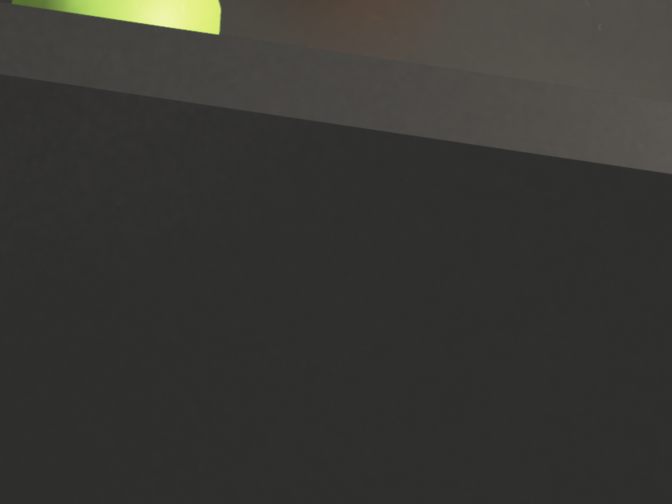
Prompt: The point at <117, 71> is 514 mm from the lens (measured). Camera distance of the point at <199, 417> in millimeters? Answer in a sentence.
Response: The depth at the point at <199, 417> is 599 mm.

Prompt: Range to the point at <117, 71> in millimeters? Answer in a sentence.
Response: Seen from the camera, the point at <117, 71> lies at a depth of 514 mm.

